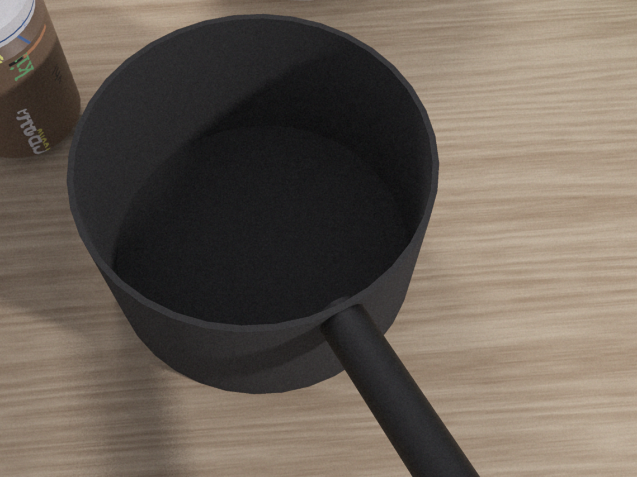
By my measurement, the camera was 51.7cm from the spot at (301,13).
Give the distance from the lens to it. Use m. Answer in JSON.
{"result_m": 0.517}
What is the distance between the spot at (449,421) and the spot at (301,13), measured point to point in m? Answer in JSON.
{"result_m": 0.248}
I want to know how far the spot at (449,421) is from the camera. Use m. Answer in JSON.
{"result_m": 0.41}
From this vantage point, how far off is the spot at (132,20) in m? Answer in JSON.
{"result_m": 0.514}
